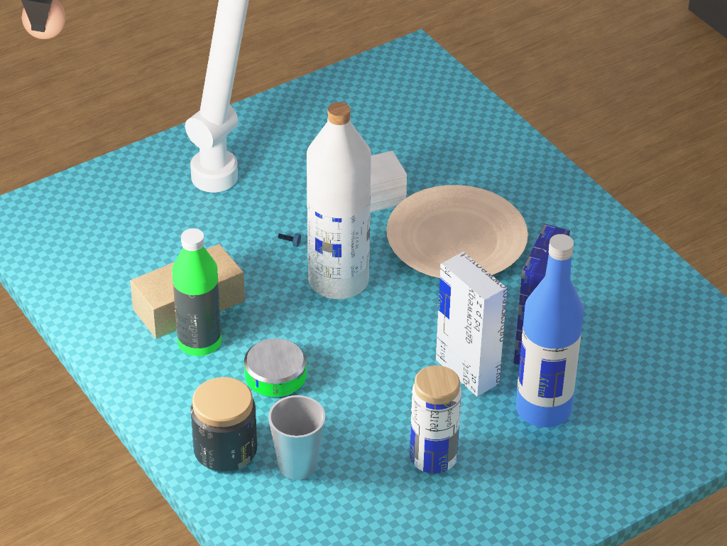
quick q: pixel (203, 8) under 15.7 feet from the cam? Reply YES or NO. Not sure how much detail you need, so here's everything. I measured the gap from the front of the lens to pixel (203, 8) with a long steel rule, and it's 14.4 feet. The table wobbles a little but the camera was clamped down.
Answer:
YES
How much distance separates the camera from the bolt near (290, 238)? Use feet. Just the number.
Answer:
9.4
